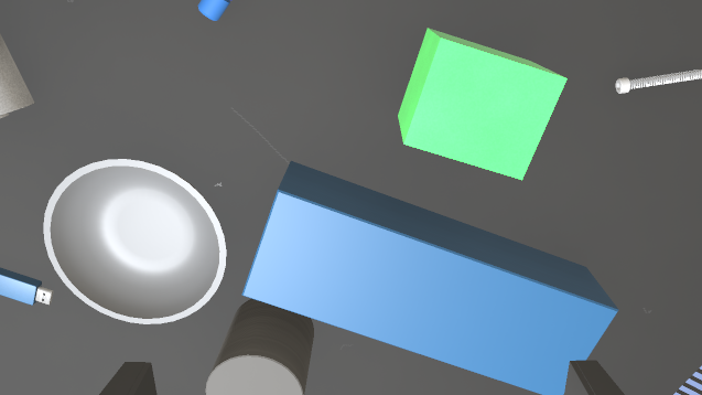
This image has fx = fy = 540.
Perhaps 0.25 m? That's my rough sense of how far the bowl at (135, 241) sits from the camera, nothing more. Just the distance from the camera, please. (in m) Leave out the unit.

0.26

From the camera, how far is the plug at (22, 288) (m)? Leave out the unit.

0.27

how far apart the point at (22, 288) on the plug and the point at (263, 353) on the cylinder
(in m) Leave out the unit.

0.13

